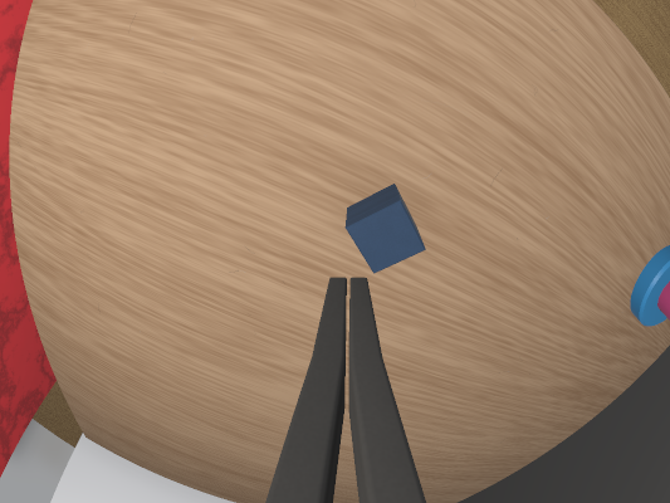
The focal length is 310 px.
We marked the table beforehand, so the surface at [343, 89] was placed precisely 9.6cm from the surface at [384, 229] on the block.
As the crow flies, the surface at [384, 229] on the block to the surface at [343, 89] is 9.6cm.
